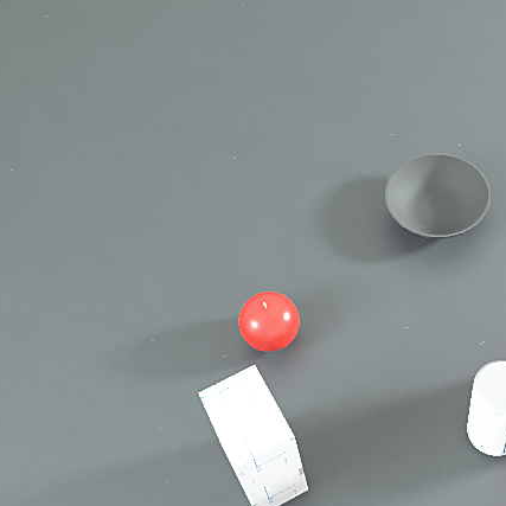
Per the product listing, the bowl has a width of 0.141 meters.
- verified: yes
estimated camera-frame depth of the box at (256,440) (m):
0.915
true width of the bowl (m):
0.141
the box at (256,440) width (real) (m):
0.067
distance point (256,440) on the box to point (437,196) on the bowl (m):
0.496
